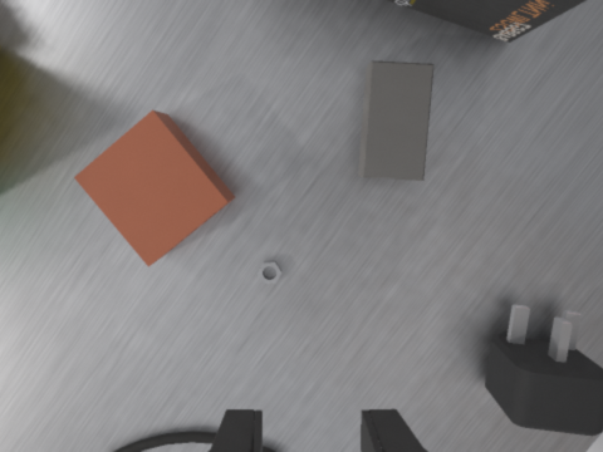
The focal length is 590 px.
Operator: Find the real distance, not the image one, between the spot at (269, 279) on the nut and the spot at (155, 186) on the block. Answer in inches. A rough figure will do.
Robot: Around 3 in
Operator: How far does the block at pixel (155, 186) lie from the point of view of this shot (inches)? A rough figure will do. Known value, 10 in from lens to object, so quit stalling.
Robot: 10 in
